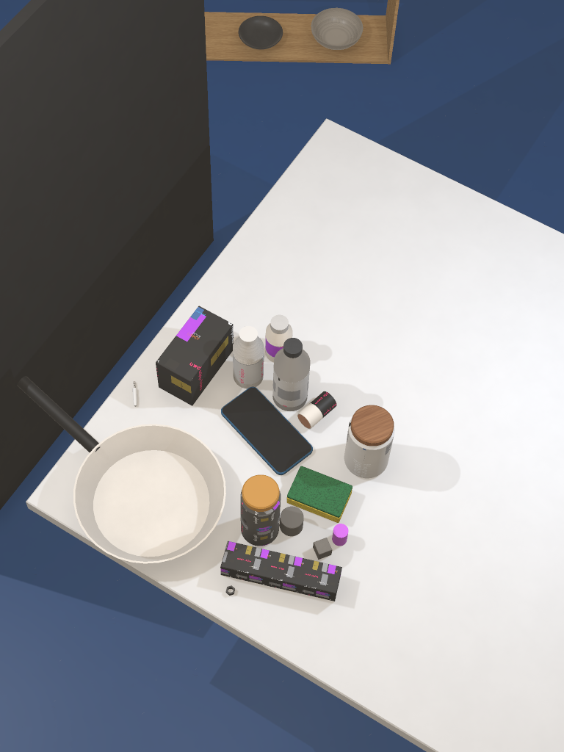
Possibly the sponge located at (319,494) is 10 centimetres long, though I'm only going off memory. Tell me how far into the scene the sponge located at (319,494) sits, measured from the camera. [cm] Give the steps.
Physical span ≈ 9.3 cm
Edges: (292, 483), (346, 504)
Span in the image = √((346 − 292)² + (504 − 483)²) = 58 px
Focal length ≈ 1290 px
Distance = focal length × physical span ÷ span in the image = 1290 × 9.3 ÷ 58 = 206.8 cm
